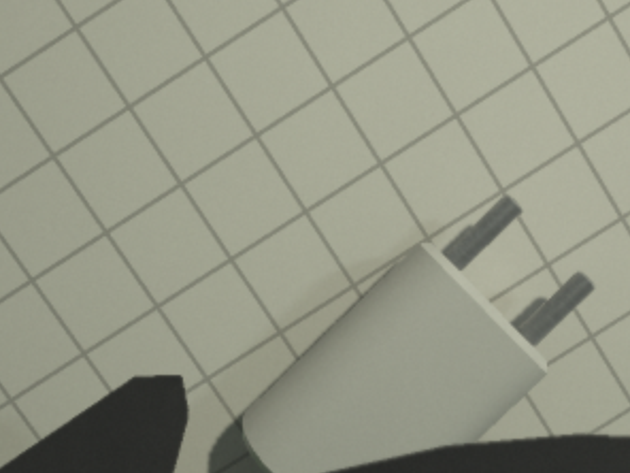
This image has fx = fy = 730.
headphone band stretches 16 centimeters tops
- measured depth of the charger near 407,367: 12 centimeters
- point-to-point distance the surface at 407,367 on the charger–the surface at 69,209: 7 centimeters
